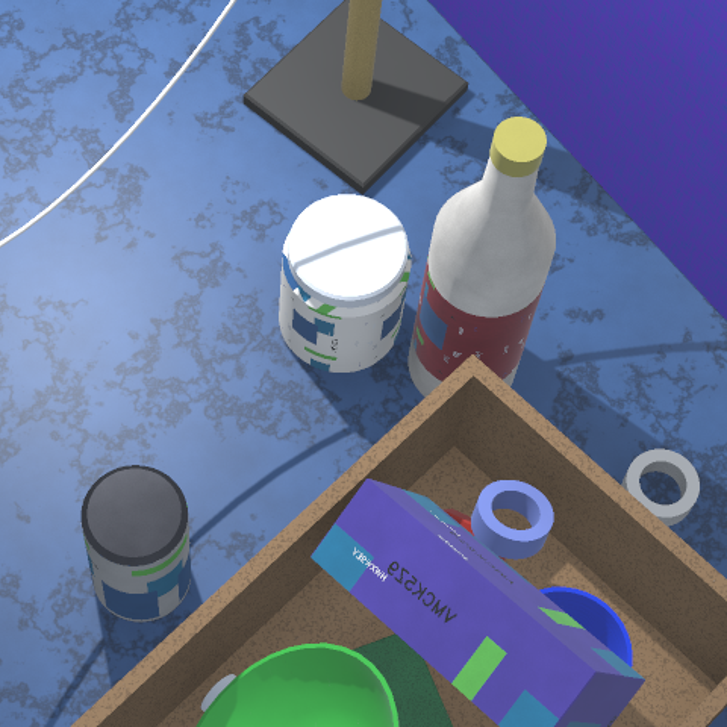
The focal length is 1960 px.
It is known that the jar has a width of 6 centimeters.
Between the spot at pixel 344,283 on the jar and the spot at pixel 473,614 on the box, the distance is 19 centimeters.
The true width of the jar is 6 centimeters.
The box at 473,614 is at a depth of 82 centimeters.
